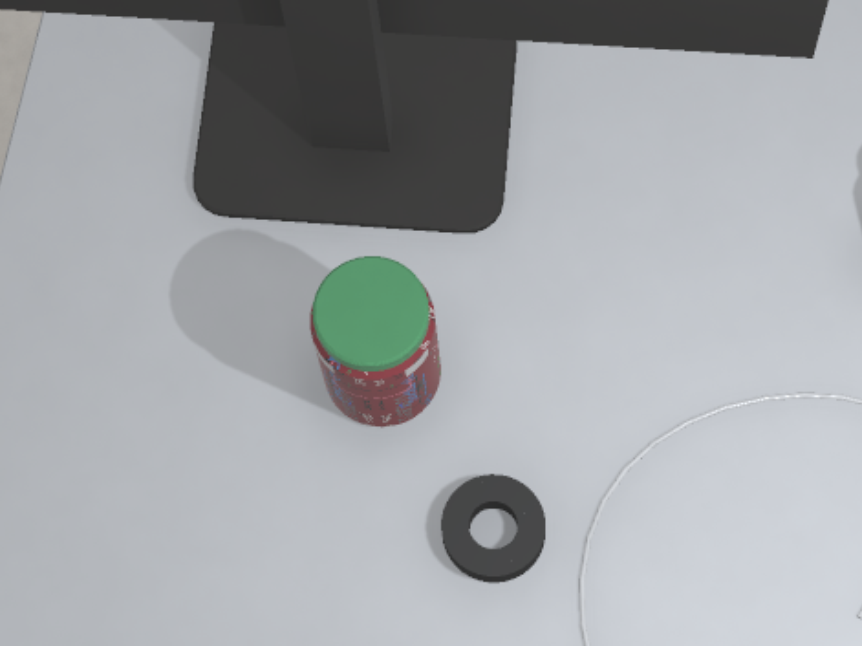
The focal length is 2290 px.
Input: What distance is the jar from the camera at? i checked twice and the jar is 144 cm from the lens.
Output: 144 cm.
